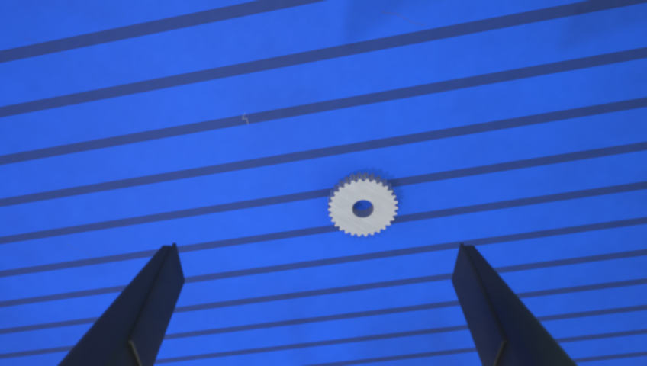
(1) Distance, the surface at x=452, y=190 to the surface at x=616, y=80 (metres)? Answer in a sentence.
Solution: In the real scene, the surface at x=452, y=190 and the surface at x=616, y=80 are separated by 0.098 m, point to point.
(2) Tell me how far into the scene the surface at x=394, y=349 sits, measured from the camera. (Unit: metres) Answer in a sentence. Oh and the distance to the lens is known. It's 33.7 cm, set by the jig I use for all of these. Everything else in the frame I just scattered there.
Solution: The depth of the surface at x=394, y=349 is 0.337 m.
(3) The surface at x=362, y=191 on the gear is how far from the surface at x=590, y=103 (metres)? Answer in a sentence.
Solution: The 3D distance between the surface at x=362, y=191 on the gear and the surface at x=590, y=103 comes to 0.134 m.
